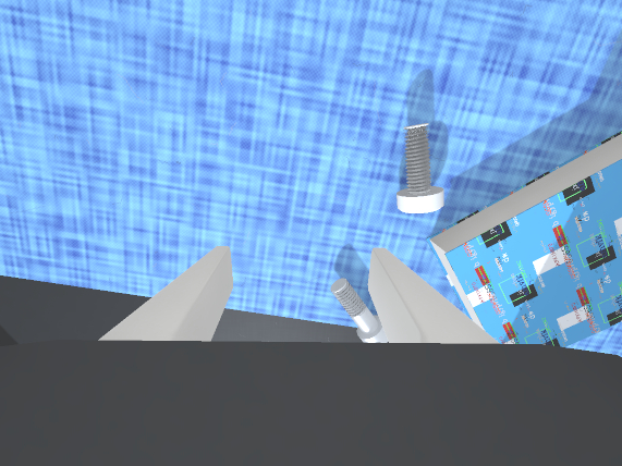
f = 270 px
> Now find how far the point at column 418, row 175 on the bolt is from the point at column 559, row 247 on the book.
10.9 cm.
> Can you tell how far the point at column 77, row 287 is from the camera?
90.4 cm.
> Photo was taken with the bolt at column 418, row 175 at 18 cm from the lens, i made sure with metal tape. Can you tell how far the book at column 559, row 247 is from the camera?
18.8 cm.
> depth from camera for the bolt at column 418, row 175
18 cm.
